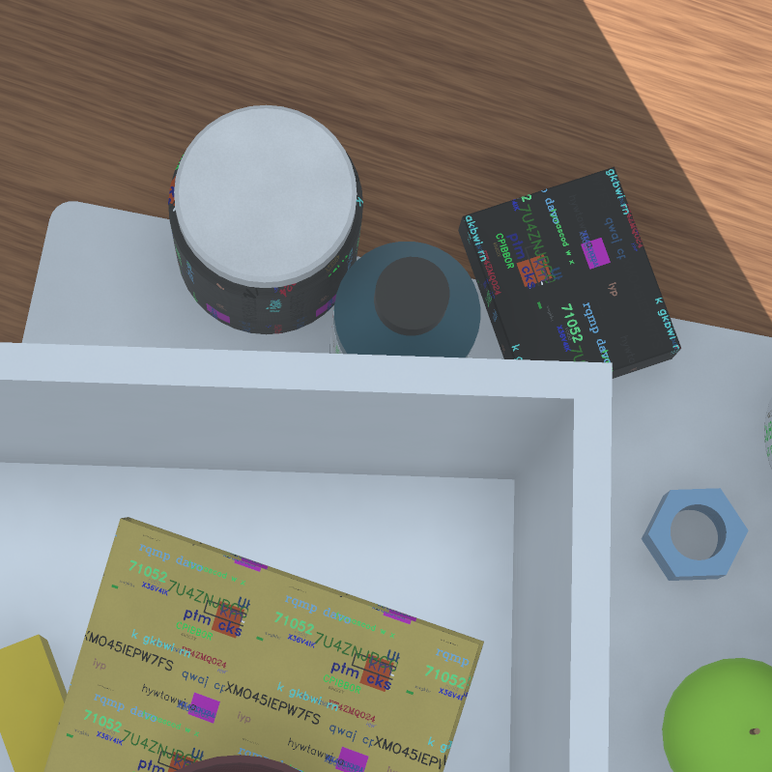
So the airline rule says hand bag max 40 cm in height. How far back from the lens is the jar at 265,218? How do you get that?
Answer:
Real span ≈ 8.1 cm
Edge pixels: (169, 219), (361, 219)
Apparent span = 361 - 169 = 192 px
Focal length ≈ 2330 px
Depth = focal length · real span / apparent span = 2330 · 8.1 / 192 = 98.3 cm
